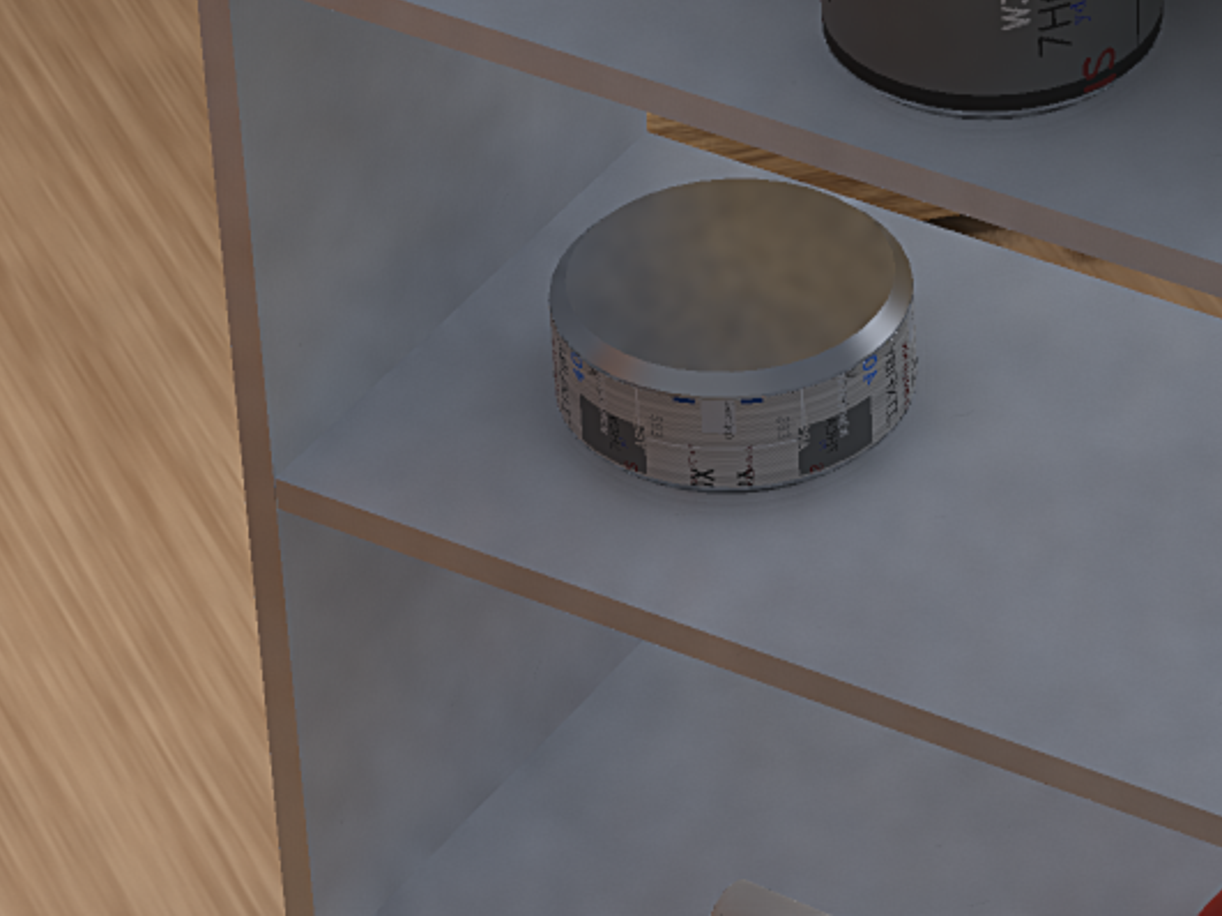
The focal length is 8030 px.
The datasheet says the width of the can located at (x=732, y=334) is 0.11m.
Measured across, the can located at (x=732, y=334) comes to 0.11m.
